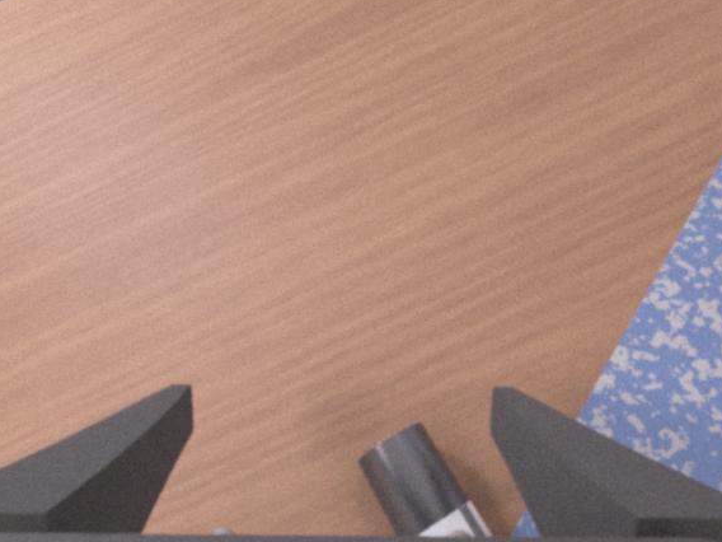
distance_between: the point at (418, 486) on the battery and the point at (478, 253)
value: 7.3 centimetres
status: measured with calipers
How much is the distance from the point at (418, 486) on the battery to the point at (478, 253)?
7.3 centimetres

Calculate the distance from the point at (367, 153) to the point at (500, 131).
Straight line: 4.7 centimetres.

